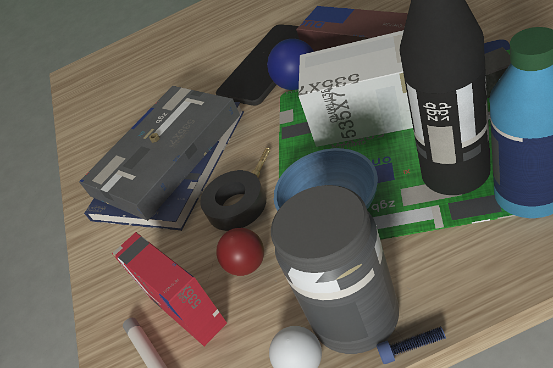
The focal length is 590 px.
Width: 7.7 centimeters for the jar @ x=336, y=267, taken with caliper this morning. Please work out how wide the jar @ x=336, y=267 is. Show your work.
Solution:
Physical size = 7.7 cm (as stated)
So the width is 7.7 cm.
